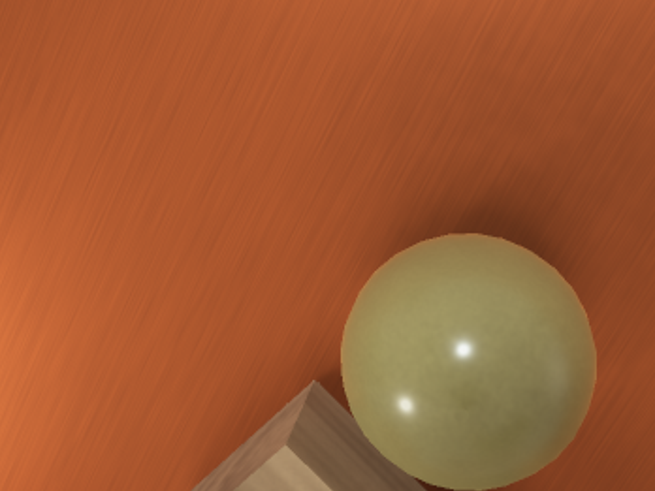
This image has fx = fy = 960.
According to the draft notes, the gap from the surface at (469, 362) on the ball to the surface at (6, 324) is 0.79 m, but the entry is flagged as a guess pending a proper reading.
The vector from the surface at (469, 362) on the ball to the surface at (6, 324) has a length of 0.1 m.
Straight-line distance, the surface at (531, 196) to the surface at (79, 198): 0.08 m.
